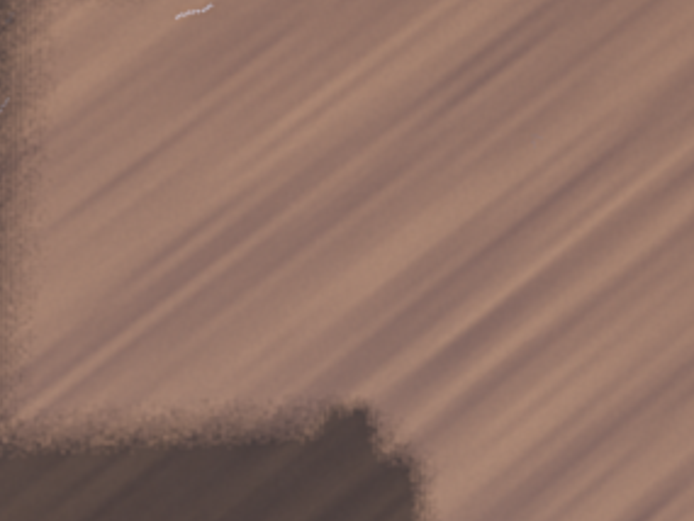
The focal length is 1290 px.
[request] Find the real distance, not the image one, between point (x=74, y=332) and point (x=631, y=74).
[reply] 90 mm
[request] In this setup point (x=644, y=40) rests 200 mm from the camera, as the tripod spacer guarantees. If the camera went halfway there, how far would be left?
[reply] 100 mm
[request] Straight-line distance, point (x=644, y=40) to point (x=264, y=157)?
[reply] 61 mm
